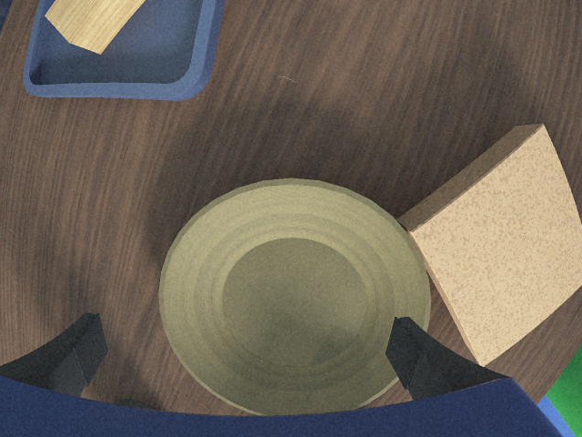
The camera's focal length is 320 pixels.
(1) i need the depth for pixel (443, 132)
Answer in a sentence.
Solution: It's 16.2 cm away.
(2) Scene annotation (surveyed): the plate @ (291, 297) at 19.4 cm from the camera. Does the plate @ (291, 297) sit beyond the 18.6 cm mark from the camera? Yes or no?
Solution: yes
